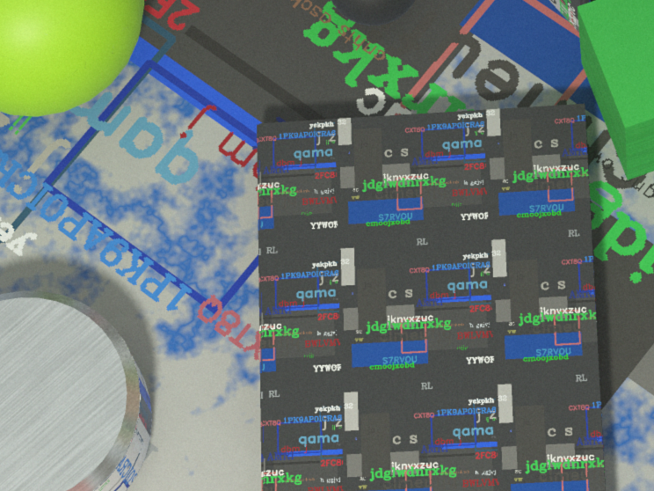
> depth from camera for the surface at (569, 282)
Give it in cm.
110.8 cm
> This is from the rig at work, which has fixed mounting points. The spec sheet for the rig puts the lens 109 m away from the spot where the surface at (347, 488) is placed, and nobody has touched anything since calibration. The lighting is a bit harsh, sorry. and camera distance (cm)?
I think there's been a mix-up: it looks like 109 cm, not 109 m.
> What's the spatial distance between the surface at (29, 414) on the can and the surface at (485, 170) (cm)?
18.9 cm
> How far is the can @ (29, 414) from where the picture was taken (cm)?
109.2 cm
